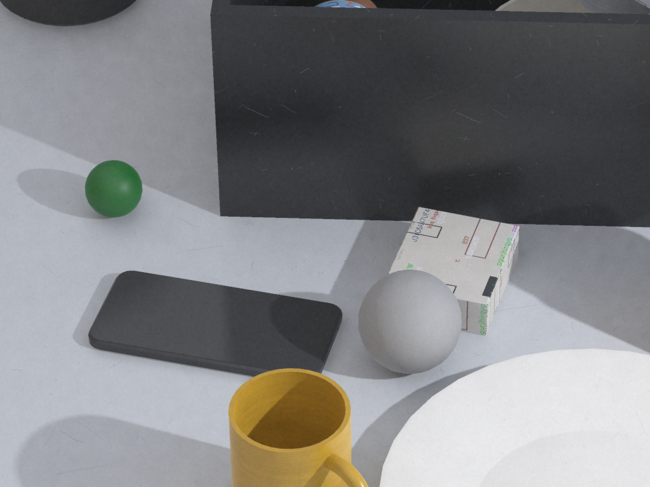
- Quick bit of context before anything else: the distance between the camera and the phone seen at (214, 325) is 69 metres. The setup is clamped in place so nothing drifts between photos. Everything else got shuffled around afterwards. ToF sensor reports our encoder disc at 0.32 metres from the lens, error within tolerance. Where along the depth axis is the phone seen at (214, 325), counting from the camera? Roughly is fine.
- It looks closer to 1.7 metres, so I'd double-check that 69 metres.
